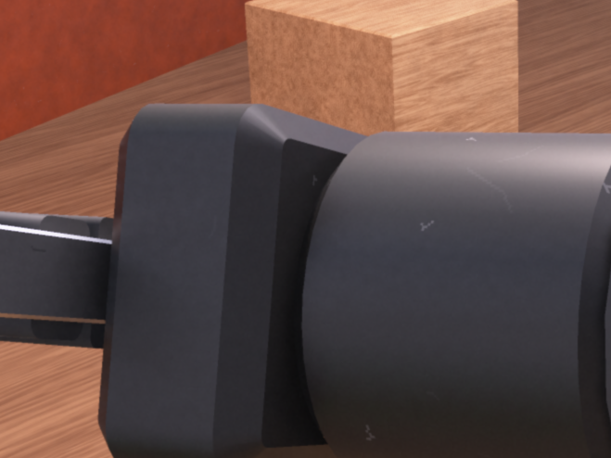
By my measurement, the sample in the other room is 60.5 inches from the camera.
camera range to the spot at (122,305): 9.1 inches
